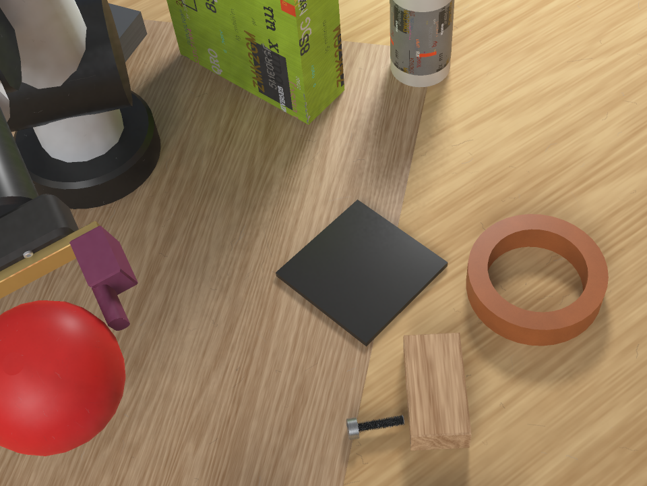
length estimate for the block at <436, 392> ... 8 cm
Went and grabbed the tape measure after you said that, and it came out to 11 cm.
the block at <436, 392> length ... 11 cm
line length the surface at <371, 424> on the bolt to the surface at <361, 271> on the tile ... 18 cm
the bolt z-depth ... 87 cm
